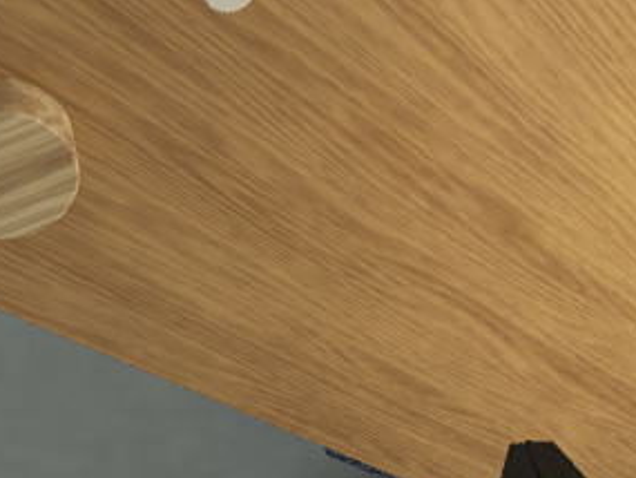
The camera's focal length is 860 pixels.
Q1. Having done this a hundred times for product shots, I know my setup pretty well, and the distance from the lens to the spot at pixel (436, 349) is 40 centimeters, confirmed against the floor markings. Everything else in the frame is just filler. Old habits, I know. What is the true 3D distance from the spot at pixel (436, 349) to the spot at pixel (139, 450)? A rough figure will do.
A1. From the spot at pixel (436, 349) to the spot at pixel (139, 450) it is 124 centimeters.

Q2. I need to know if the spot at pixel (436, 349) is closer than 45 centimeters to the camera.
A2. Yes.

